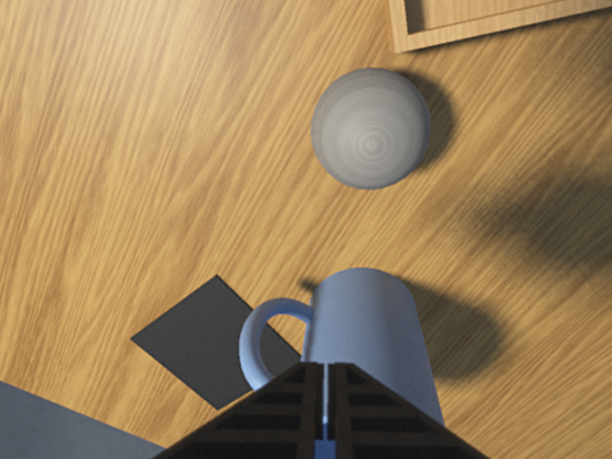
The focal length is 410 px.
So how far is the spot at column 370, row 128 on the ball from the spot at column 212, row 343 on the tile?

Approximately 203 millimetres.

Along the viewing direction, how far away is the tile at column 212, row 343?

Approximately 297 millimetres.

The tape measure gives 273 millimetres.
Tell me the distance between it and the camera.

273 millimetres.

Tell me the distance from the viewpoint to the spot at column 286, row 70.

Approximately 195 millimetres.

